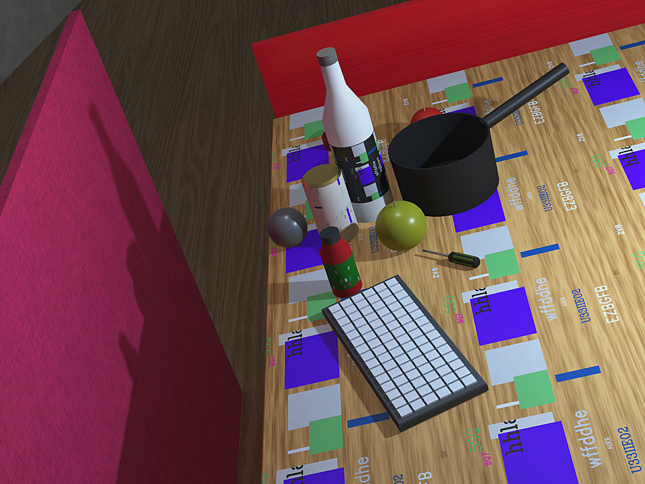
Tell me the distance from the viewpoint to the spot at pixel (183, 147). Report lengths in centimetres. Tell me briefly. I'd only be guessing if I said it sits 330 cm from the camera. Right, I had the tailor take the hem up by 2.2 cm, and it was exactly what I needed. About 385 cm.
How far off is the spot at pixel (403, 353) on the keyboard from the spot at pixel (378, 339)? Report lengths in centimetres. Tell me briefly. Roughly 5 cm in a straight line.
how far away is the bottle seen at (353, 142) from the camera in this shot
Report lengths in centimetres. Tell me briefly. Depth: 183 cm.
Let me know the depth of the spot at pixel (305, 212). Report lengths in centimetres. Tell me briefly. Somewhere near 200 cm.
